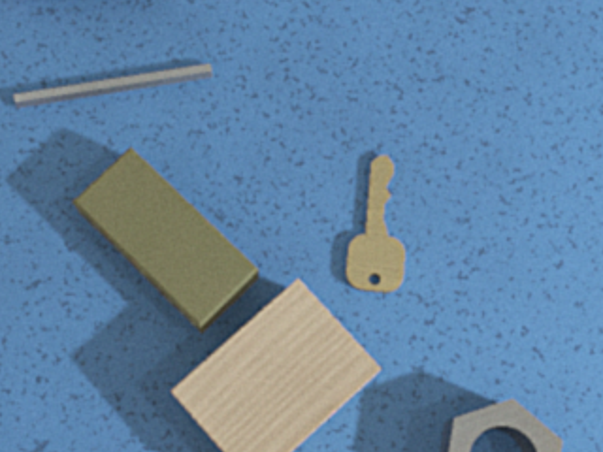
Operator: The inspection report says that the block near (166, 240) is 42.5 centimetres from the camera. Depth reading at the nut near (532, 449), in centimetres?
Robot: 41.3
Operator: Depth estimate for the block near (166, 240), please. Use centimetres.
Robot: 42.5
